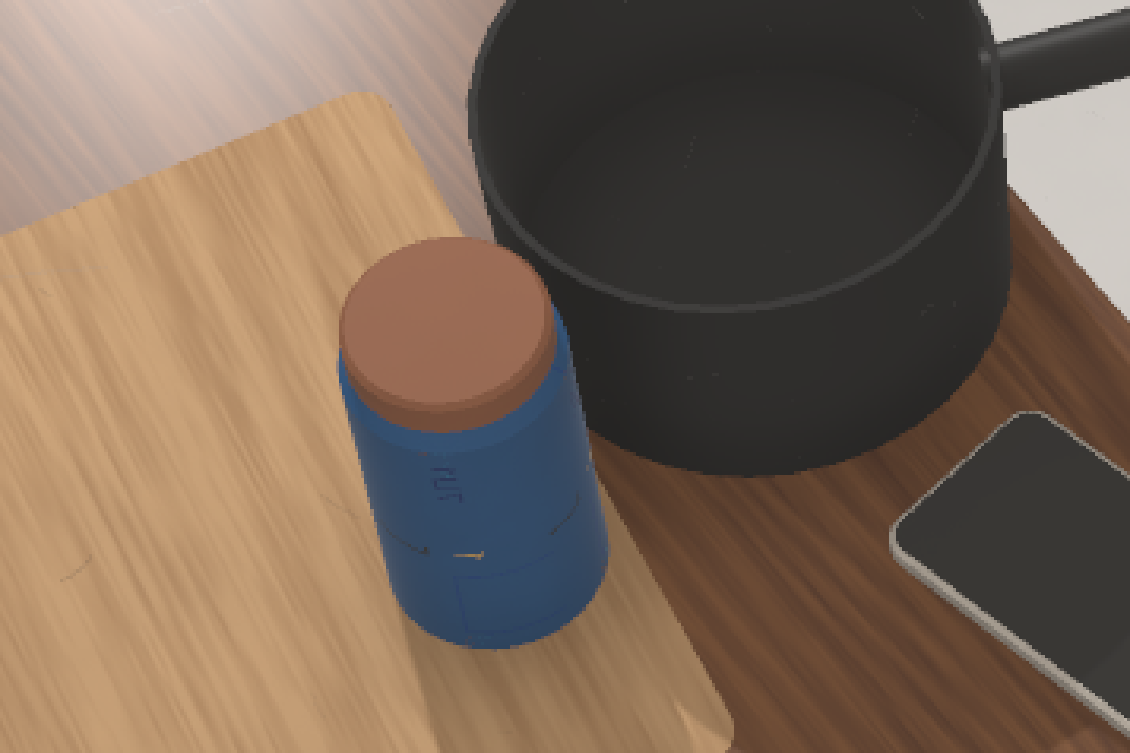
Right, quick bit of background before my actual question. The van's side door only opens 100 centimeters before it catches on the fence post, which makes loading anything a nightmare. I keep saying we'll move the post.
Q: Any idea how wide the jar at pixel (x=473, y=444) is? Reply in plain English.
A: Maybe 7 centimeters.
